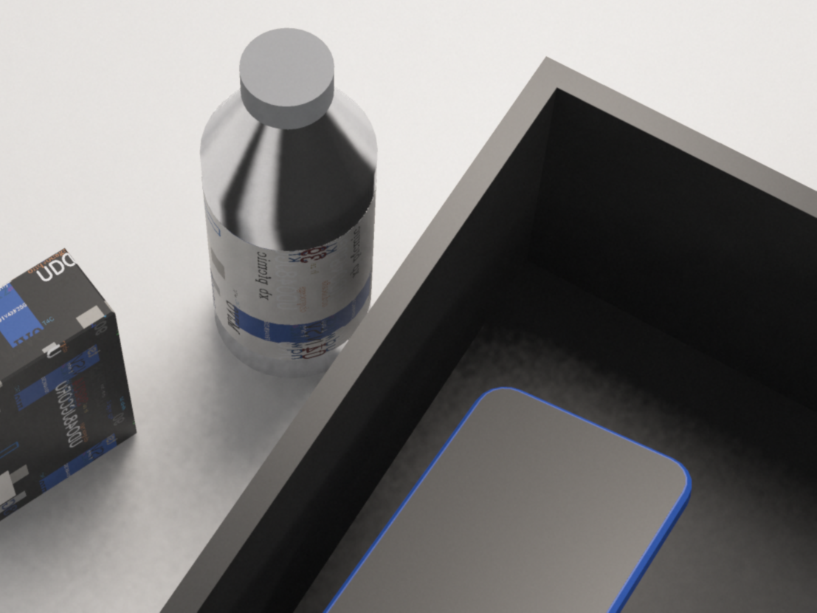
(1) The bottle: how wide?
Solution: My estimate is 0.058 m.
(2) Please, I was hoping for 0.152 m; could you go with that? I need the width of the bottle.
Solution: 0.058 m or so.
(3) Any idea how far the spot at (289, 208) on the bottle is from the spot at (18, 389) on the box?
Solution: Roughly 0.107 m.
